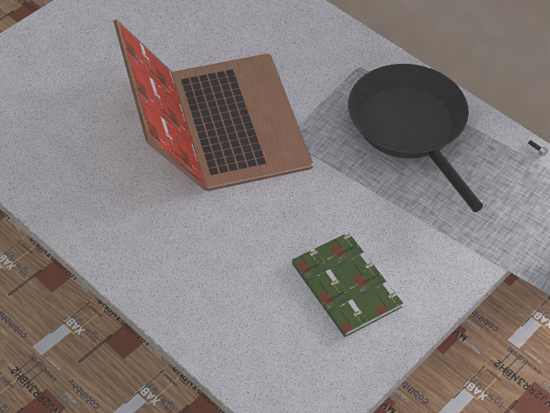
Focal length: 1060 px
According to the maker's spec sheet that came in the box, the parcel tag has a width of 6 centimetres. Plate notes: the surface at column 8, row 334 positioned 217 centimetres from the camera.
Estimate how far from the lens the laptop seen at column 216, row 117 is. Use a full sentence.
Relative to the camera, the laptop seen at column 216, row 117 sits at a depth of 172 centimetres.
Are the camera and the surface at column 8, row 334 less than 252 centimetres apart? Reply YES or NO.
YES.
